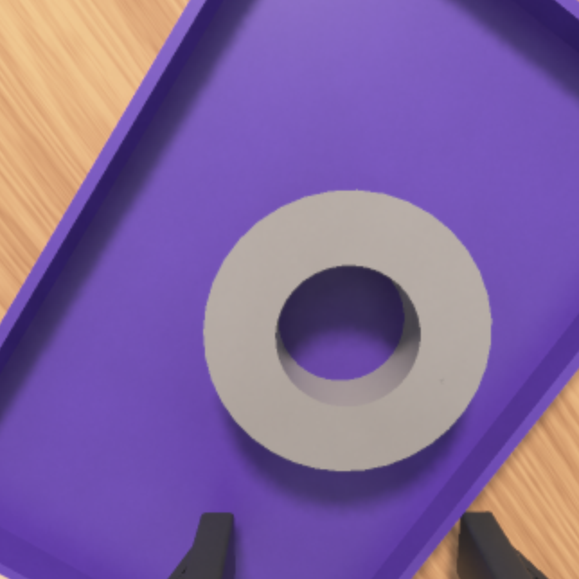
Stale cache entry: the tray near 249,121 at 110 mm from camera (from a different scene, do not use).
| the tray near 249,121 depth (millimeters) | 135 |
